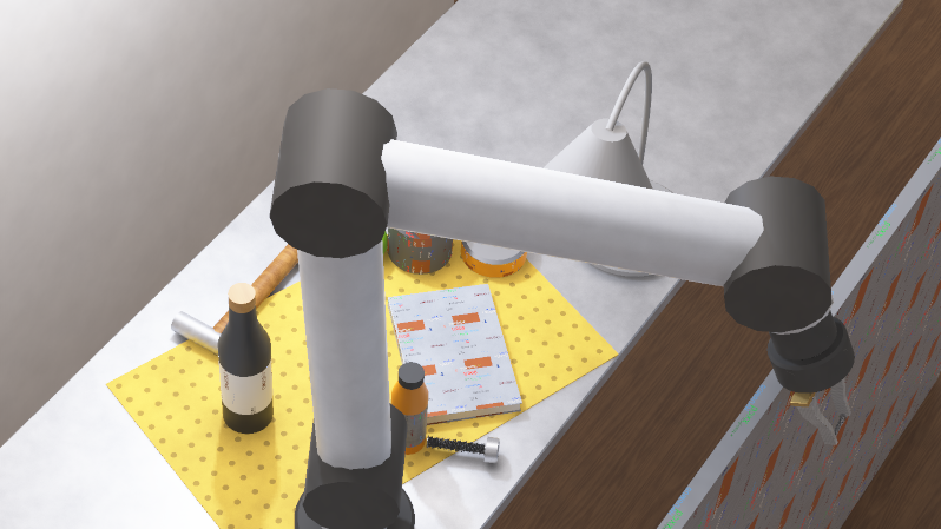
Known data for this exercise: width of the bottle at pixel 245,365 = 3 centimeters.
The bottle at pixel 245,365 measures 3 centimeters across.
